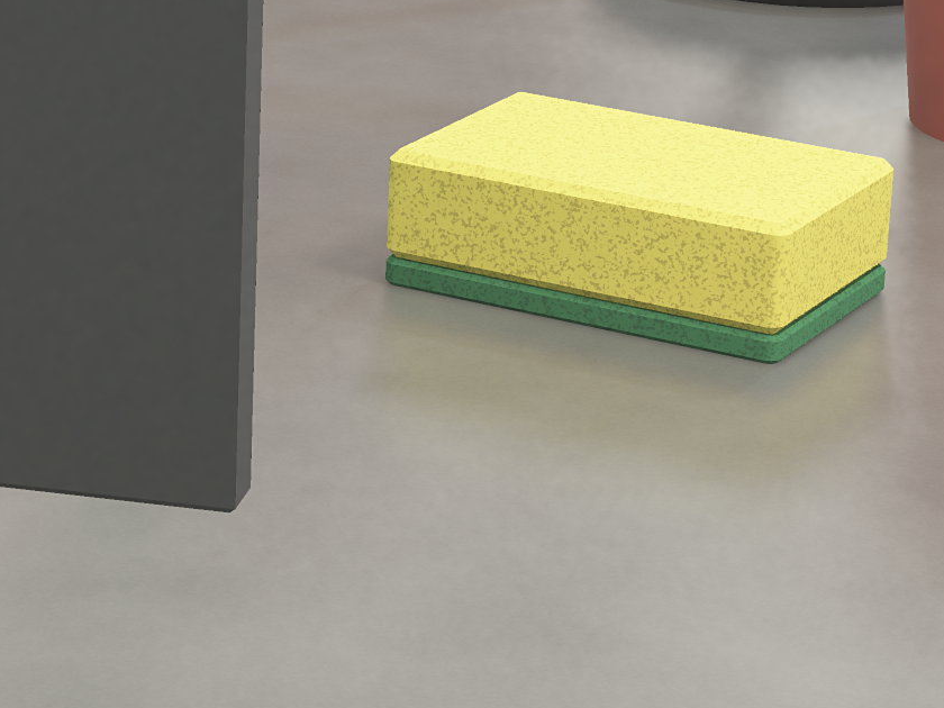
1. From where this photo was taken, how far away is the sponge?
Maybe 792 millimeters.
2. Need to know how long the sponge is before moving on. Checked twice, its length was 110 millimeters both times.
That's given as 110 millimeters.
